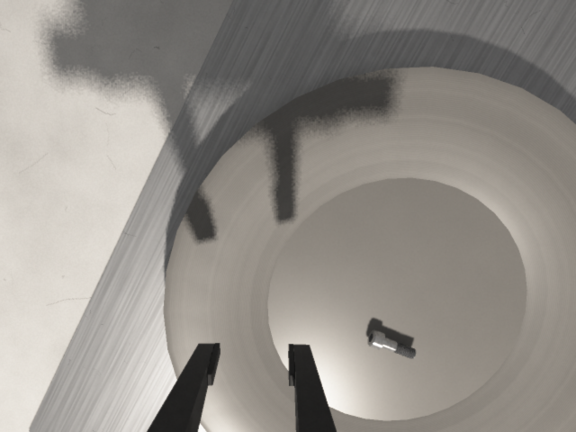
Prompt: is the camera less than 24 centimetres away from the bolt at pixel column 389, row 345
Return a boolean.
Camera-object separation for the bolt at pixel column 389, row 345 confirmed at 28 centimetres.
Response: false

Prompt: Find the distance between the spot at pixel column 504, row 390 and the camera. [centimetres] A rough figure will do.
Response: 29 centimetres

